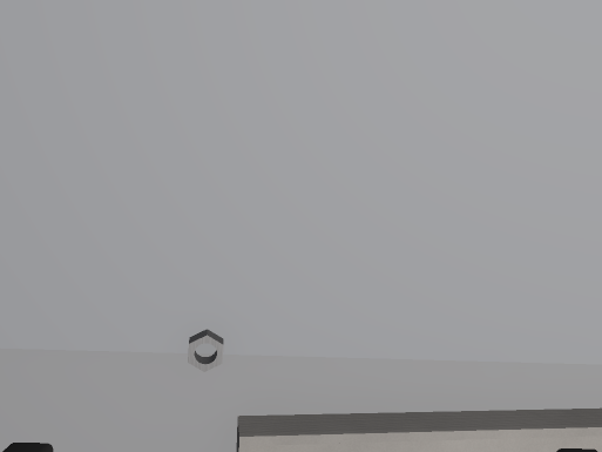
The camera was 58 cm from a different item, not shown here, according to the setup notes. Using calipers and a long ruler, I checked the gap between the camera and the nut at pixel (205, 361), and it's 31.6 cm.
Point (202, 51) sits 29.2 cm from the camera.
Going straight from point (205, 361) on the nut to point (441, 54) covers 17 cm.
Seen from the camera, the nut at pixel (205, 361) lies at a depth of 31.6 cm.
